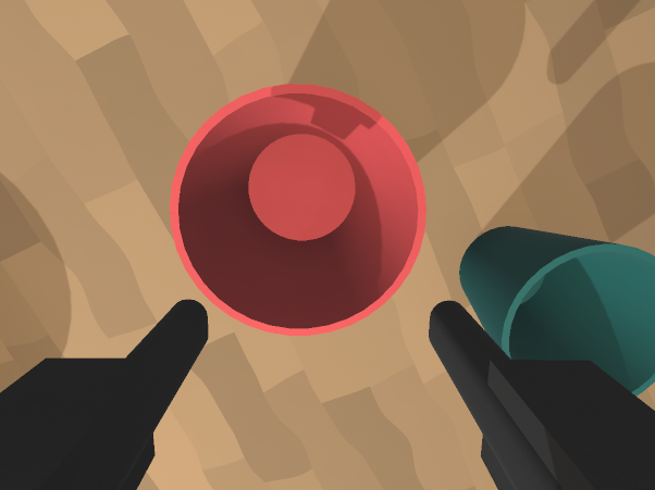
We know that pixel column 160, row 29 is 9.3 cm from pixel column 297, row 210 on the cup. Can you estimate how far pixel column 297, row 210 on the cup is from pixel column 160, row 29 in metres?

0.093 meters

